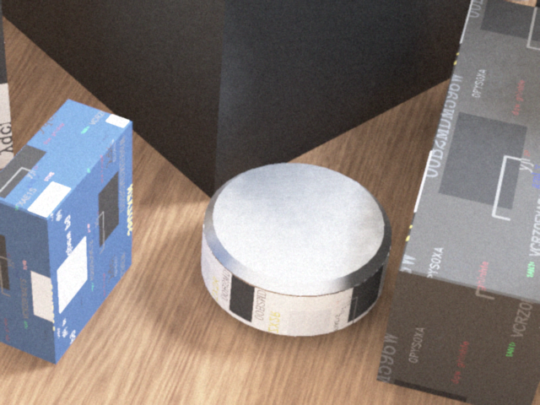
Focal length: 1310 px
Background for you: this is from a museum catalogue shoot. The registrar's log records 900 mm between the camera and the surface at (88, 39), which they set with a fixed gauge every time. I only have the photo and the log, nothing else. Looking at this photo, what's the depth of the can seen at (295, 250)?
764 mm
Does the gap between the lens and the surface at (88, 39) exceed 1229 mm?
no
